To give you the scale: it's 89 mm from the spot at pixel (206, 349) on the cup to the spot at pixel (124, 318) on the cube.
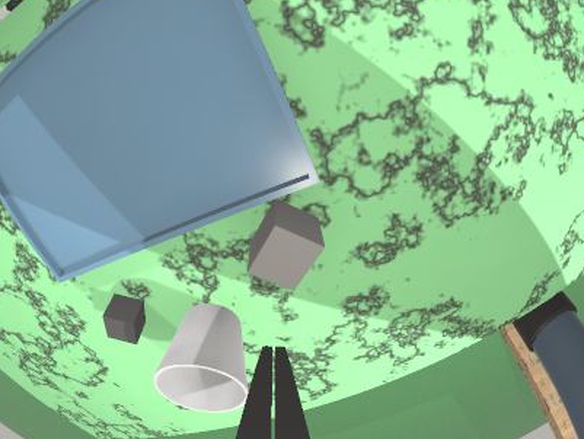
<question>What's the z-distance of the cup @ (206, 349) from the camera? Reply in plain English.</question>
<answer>That's 226 mm.</answer>
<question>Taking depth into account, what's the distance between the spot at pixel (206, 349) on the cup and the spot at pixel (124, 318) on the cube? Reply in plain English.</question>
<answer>Straight line: 89 mm.</answer>
